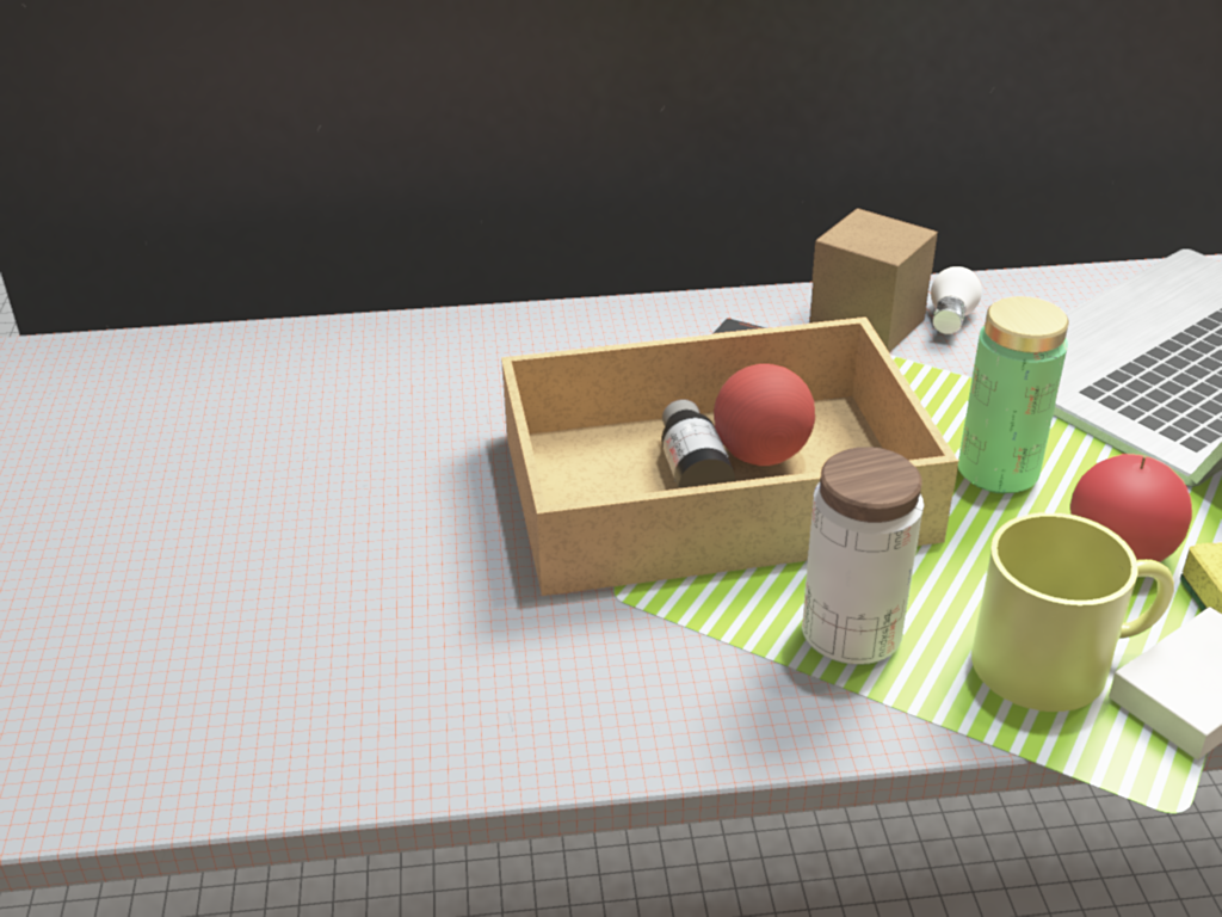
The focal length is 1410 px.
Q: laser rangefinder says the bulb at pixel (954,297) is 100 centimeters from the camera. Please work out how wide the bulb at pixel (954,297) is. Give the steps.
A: Distance from the camera ≈ 100.0 cm (from the question)
Edge pixels: (932, 300), (979, 300)
Apparent size = 979 - 932 = 47 px
Real size = distance from the camera · apparent size / focal length = 100.0 · 47 / 1410 = 3.3 cm
